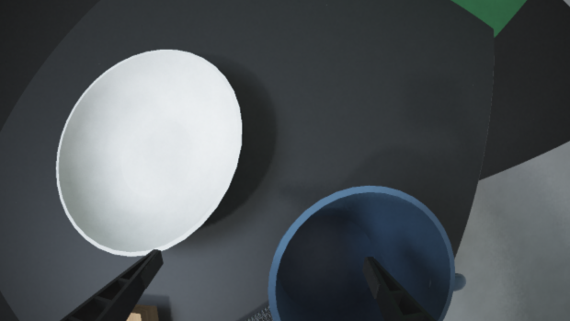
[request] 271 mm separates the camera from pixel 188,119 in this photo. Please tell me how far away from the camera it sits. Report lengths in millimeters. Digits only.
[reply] 271
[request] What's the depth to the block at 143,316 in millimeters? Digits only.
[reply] 188
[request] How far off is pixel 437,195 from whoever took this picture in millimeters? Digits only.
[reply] 258
